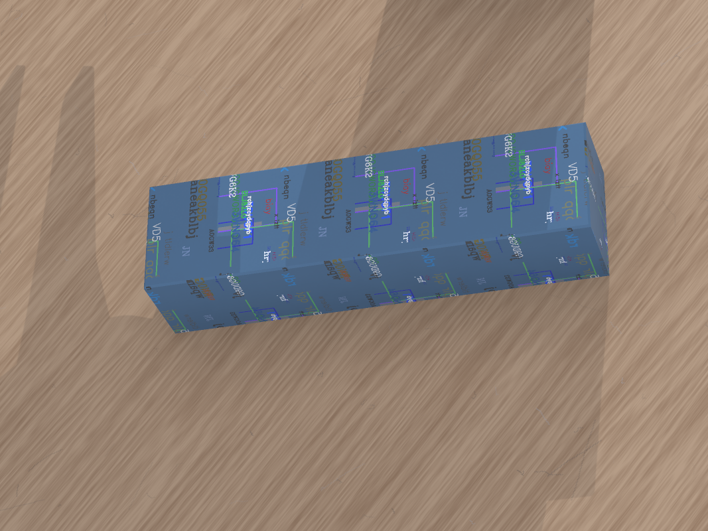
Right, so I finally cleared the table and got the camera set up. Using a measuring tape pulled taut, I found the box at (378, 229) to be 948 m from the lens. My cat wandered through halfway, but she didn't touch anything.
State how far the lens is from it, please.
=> 948 m can't be right. It looks like about 948 millimetres.
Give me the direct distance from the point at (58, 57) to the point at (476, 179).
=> roughly 233 millimetres
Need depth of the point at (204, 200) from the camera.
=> roughly 978 millimetres
